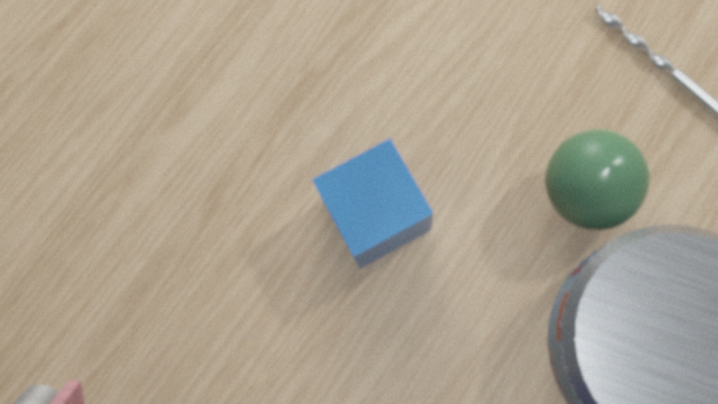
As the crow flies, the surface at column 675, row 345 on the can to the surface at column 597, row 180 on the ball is 6cm.
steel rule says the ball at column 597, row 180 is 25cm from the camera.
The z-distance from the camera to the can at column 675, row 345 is 24cm.
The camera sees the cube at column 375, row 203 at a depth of 26cm.
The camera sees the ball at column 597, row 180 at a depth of 25cm.
